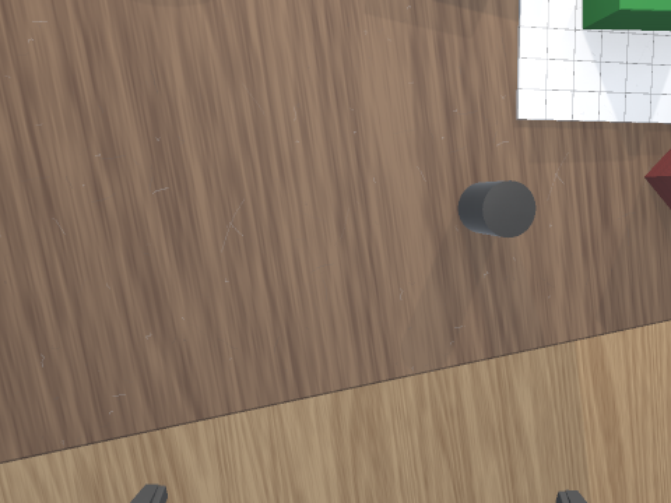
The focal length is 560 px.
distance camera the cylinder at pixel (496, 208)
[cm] roughly 29.7 cm
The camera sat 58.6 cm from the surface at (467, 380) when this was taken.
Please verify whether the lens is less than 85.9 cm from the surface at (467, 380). yes
